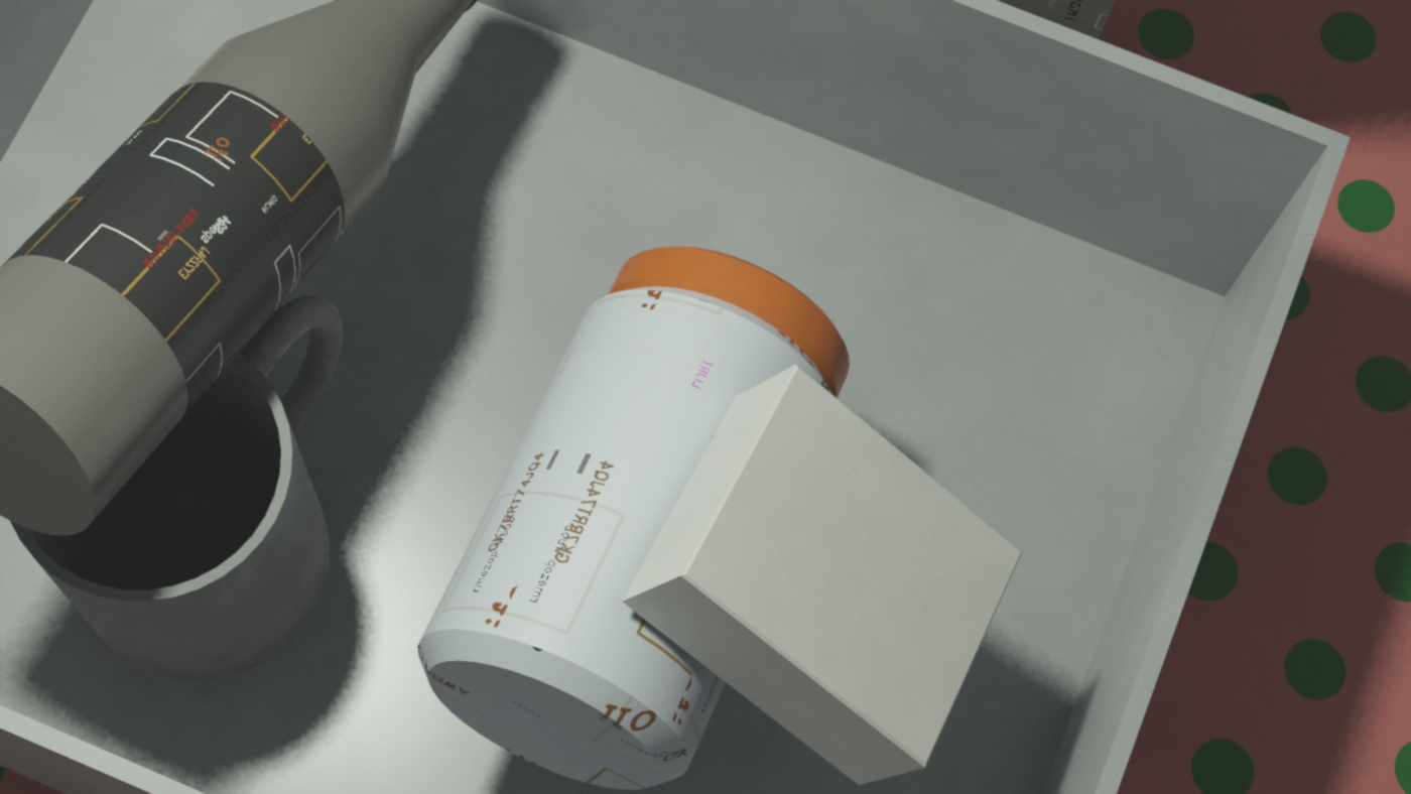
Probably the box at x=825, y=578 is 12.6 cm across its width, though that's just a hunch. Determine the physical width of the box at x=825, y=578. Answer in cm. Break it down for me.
Distance from the camera ≈ 62.5 cm
Edges: (694, 471), (964, 681)
Apparent span = sqrt((964 - 694)^2 + (681 - 471)^2) = 342 px
Focal length ≈ 2370 px
Real span = distance from the camera * apparent span / focal length = 62.5 * 342 / 2370 = 9.0 cm
